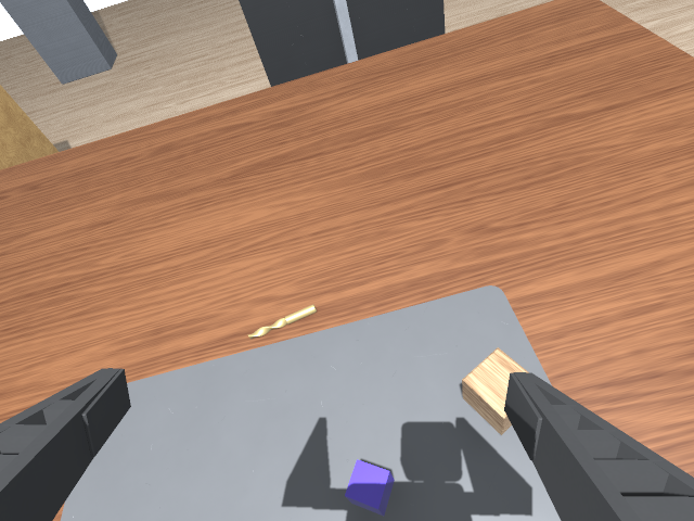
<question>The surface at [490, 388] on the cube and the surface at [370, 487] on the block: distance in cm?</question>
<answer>About 12.6 cm.</answer>
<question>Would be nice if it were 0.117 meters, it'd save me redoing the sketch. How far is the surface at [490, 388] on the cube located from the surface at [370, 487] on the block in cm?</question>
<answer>About 12.6 cm.</answer>
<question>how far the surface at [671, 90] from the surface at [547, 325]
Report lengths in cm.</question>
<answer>About 43.5 cm.</answer>
